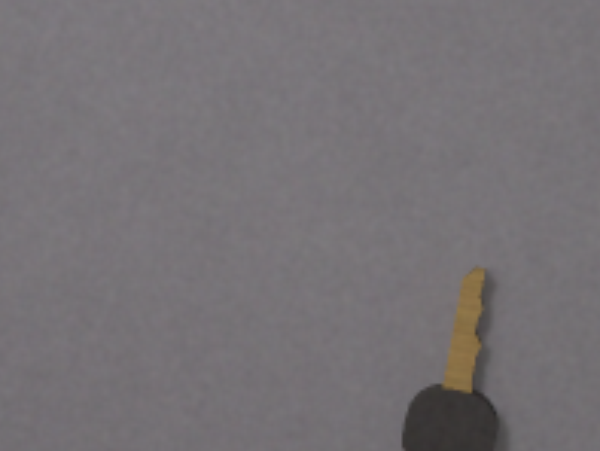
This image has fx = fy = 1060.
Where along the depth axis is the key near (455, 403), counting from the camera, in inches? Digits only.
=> 9
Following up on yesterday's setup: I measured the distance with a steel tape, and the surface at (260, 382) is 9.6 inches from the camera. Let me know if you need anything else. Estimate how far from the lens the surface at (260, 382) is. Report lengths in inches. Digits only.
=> 9.6
